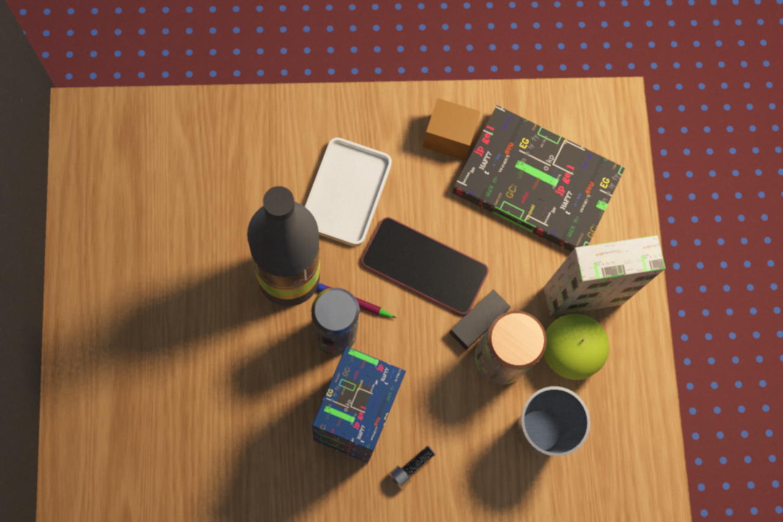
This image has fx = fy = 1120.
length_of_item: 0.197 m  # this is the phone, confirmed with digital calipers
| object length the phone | 0.197 m. |
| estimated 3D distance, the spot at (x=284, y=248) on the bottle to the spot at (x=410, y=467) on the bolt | 0.43 m. |
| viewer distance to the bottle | 1.55 m. |
